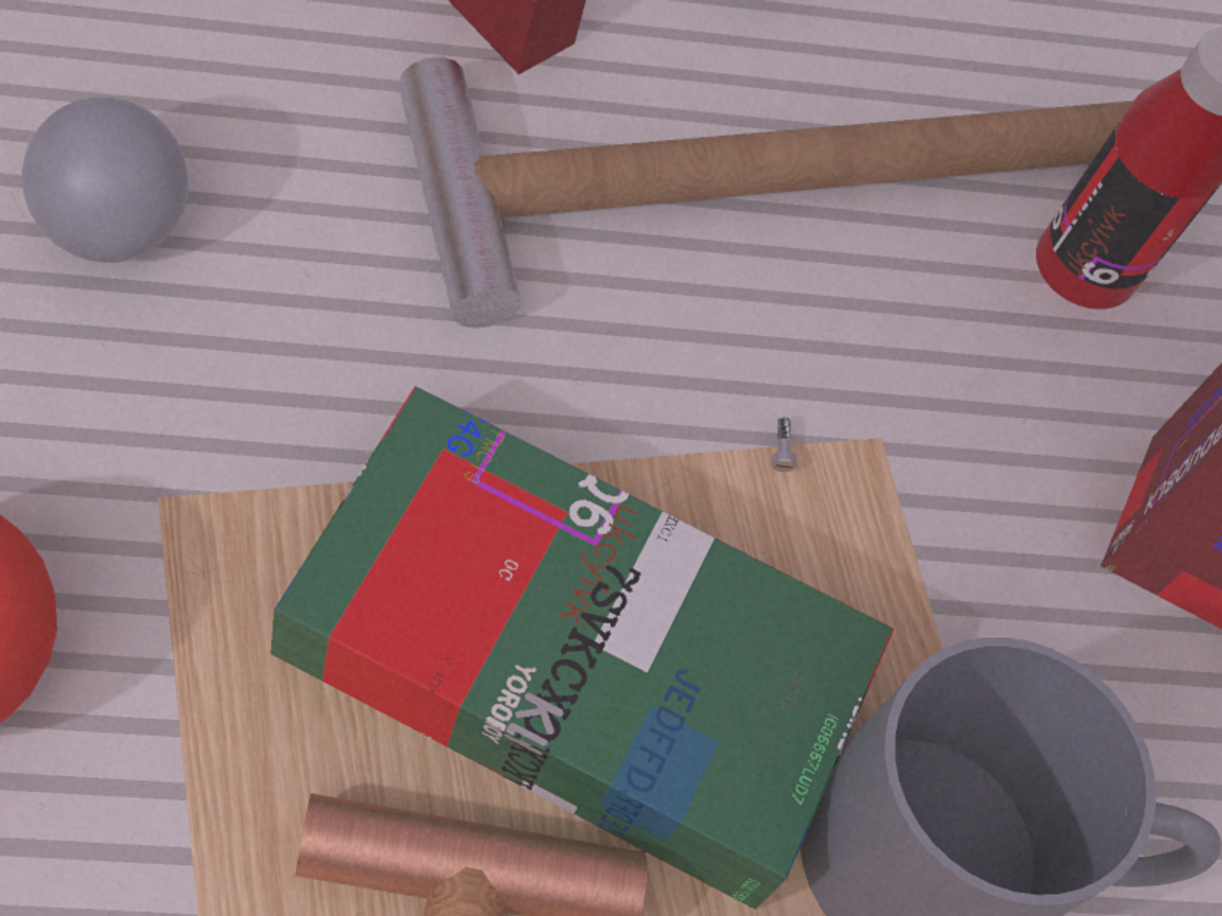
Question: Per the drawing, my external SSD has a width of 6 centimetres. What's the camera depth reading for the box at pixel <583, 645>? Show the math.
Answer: Physical size ≈ 18.4 cm
Edges: (337, 512), (832, 773)
Size in the image = sqrt((832 - 337)^2 + (773 - 512)^2) = 560 px
Focal length ≈ 1830 px
Distance from the camera = focal length * physical size / size in the image = 1830 * 18.4 / 560 = 60.1 cm
